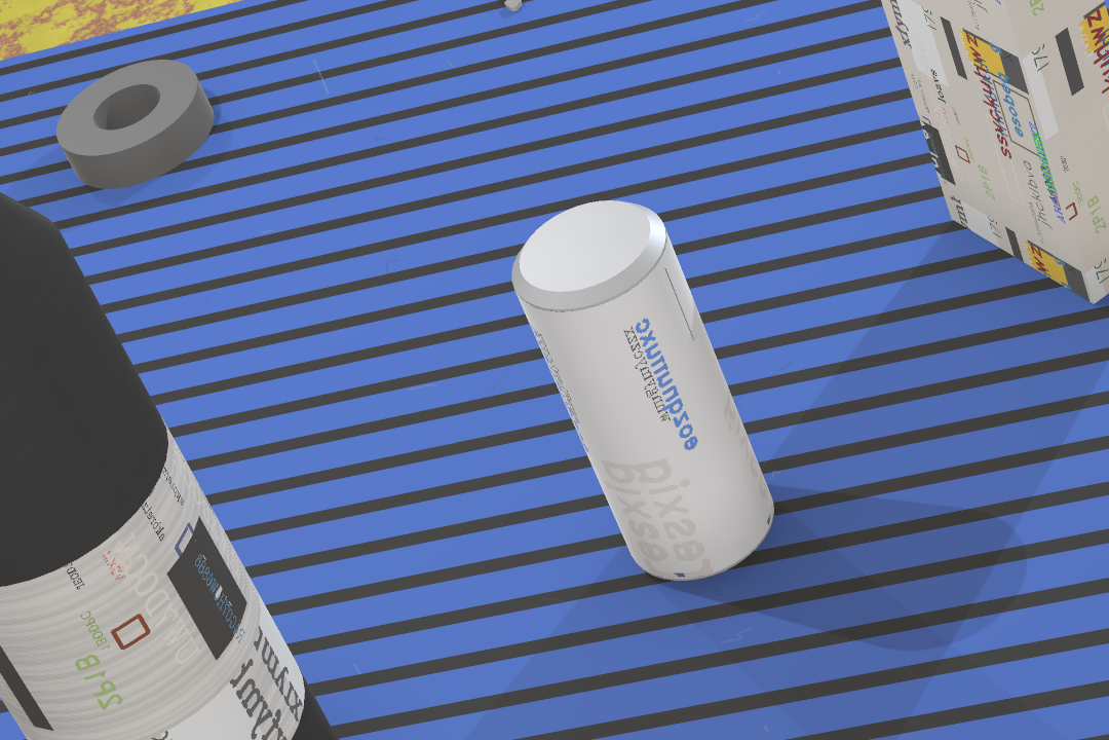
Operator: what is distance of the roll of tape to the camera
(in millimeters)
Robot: 1420 mm
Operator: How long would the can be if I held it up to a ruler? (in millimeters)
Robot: 139 mm
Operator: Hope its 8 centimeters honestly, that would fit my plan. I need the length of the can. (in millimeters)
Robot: 139 mm
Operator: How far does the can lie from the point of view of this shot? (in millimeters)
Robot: 1059 mm
